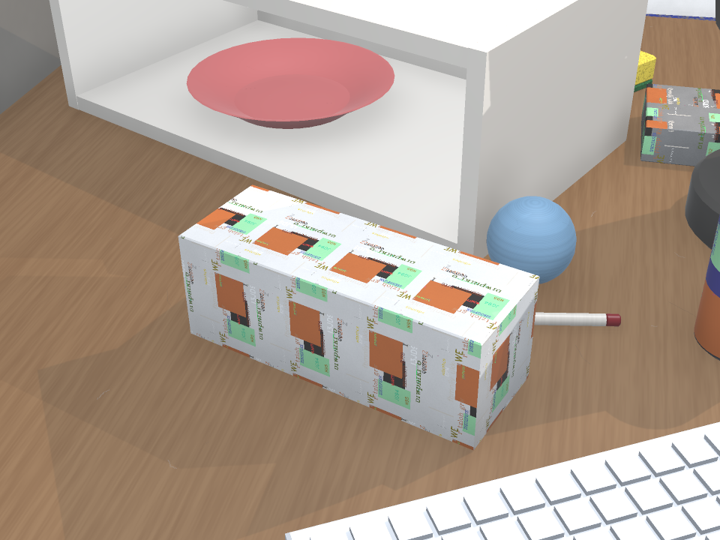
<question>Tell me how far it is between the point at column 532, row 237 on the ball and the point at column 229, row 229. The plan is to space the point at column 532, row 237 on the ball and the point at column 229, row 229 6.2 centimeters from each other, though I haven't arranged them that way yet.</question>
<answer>18.5 centimeters</answer>
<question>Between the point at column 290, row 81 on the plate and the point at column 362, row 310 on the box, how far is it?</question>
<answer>41.4 centimeters</answer>
